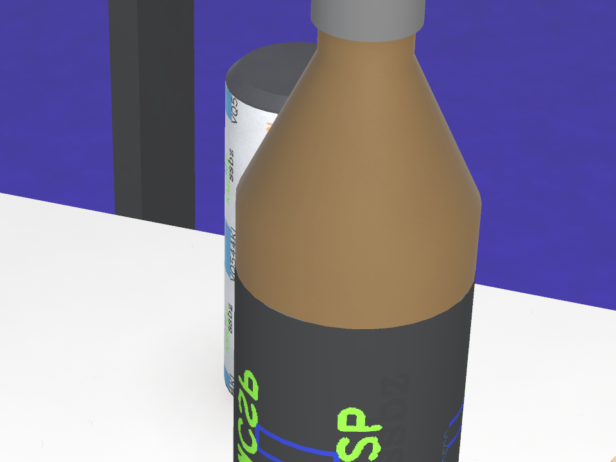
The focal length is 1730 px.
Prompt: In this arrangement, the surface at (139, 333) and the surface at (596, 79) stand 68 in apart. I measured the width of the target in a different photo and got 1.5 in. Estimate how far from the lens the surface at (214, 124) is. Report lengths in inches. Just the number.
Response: 82

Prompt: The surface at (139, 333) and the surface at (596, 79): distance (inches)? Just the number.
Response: 68

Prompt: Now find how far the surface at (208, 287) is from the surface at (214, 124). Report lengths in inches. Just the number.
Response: 59.1

